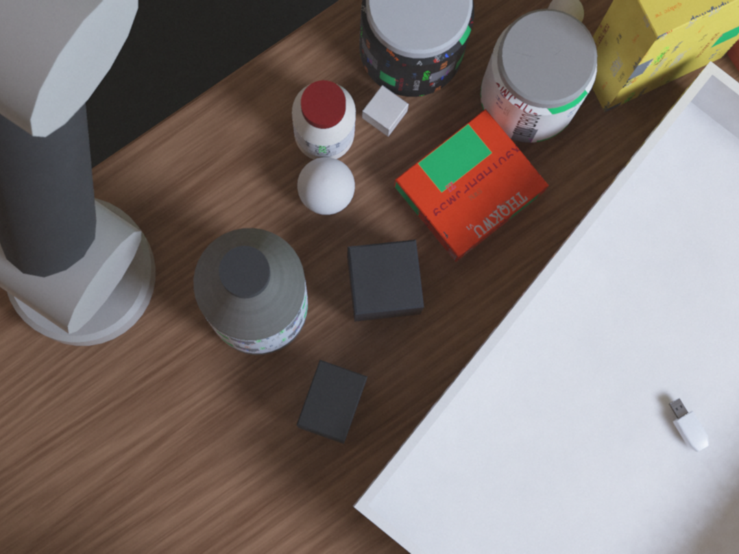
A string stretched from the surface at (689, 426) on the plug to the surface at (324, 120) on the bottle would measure 33 centimetres.
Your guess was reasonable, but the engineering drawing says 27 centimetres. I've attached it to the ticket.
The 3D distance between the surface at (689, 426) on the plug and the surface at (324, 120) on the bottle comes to 27 centimetres.
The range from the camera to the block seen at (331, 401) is 89 centimetres.
